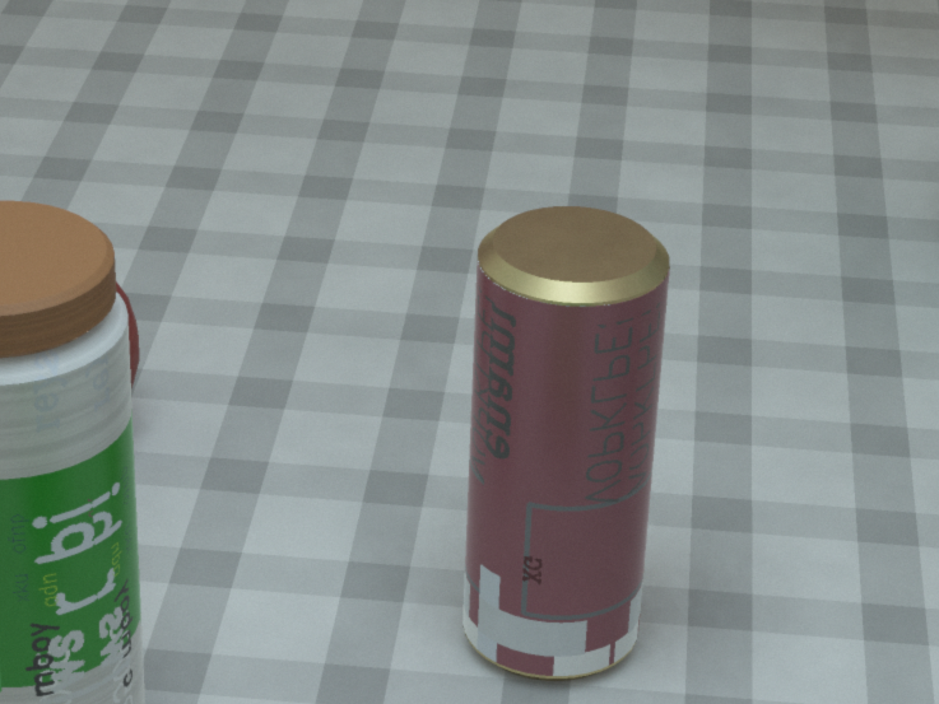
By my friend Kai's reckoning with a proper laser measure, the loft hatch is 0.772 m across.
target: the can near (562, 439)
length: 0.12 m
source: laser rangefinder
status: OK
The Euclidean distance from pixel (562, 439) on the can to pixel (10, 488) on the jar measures 0.132 m.
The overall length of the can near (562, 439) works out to 0.12 m.
